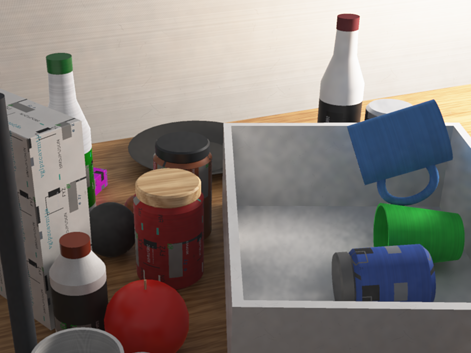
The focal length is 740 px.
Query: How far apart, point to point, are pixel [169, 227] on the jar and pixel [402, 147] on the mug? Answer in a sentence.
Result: Going straight from pixel [169, 227] on the jar to pixel [402, 147] on the mug covers 276 millimetres.
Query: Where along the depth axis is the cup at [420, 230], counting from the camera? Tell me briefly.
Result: The camera depth at the cup at [420, 230] is 817 millimetres.
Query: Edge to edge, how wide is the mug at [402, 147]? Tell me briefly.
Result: Measured across, the mug at [402, 147] comes to 101 millimetres.
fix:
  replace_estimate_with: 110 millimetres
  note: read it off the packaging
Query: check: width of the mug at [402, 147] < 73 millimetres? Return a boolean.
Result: false
